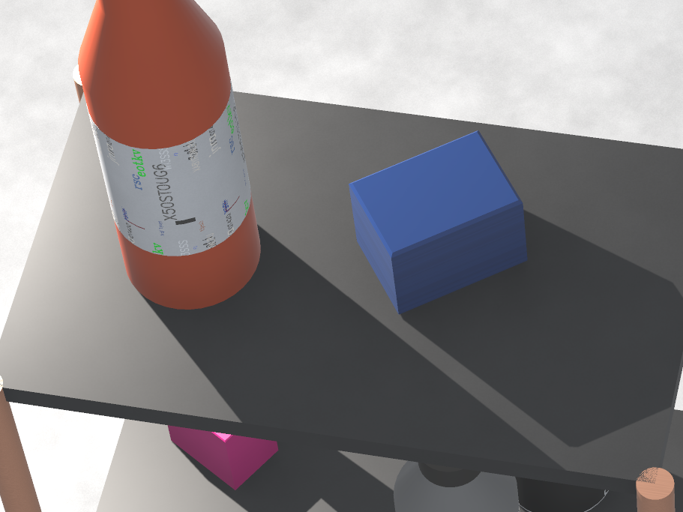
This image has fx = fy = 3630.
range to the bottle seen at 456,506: 1.61 m
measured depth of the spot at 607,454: 1.51 m
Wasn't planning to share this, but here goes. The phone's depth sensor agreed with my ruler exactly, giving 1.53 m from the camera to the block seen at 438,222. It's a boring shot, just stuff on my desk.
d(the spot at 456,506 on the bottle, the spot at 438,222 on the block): 0.15 m
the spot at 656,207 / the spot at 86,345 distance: 0.25 m
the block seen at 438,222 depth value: 1.53 m
